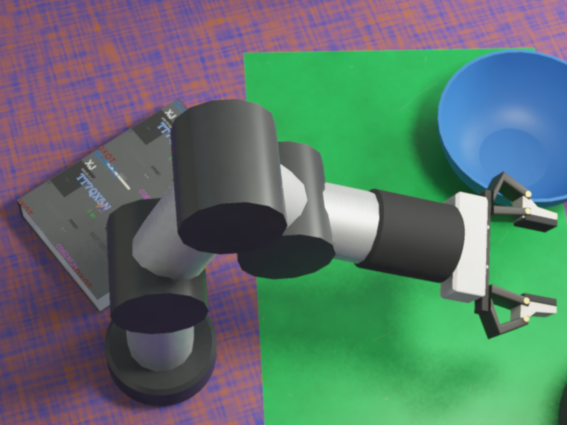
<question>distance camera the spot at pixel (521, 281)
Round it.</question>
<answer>49 in</answer>
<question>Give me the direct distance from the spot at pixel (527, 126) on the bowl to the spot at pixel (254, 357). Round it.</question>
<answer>15 in</answer>
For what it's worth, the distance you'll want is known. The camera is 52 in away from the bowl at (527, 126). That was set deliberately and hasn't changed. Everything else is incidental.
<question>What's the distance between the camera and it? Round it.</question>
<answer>52 in</answer>
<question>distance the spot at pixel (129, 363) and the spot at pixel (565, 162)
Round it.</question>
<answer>19 in</answer>
